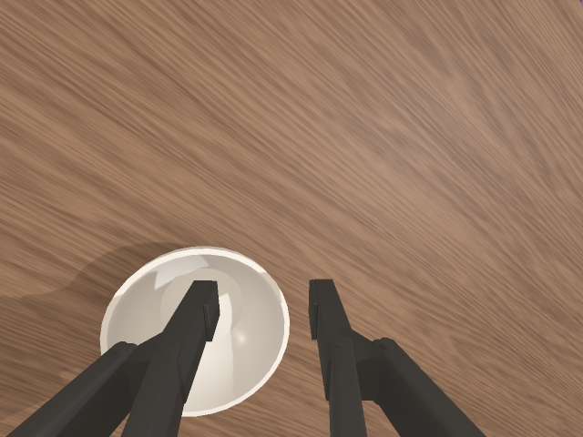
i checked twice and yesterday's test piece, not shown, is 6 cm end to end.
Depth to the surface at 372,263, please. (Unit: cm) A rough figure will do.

23 cm

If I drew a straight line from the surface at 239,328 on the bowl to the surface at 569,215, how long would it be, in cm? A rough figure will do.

29 cm

